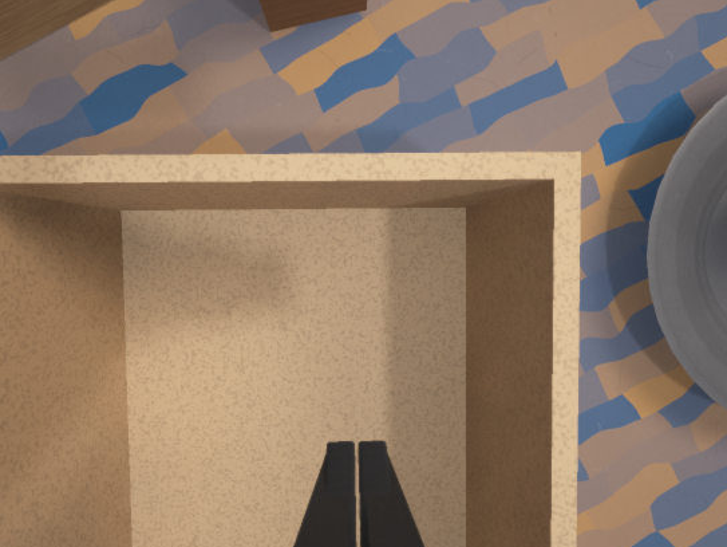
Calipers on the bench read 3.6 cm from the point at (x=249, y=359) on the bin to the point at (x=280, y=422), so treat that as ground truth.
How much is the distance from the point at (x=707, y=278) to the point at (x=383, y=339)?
Straight line: 16.8 cm.
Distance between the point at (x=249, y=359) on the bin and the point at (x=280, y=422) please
Straight line: 3.6 cm.
